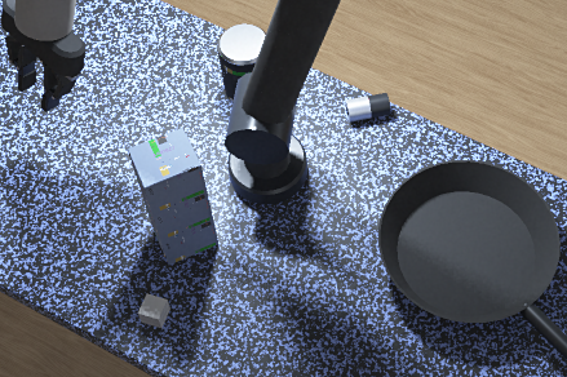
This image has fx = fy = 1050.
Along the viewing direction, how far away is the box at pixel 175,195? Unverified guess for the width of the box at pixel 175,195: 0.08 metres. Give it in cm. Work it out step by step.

Real size: about 7.5 cm
Edge pixels: (147, 205), (205, 186)
Apparent size = sqrt((205 - 147)^2 + (205 - 186)^2) = 61 px
Depth = focal length * real size / apparent size = 1050 * 7.5 / 61 = 129.1 cm
